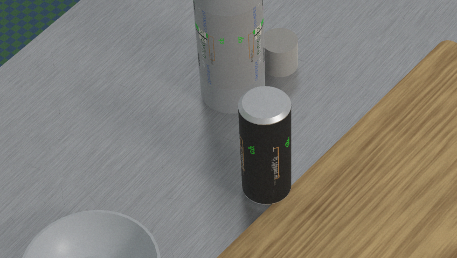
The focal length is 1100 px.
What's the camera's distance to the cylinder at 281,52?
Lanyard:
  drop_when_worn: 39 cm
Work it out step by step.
True span ≈ 3.9 cm
Opposite edges: (264, 52), (297, 52)
Span in the image = 297 − 264 = 33 px
Distance from the camera = focal length × true span / span in the image = 1100 × 3.9 / 33 = 130.0 cm
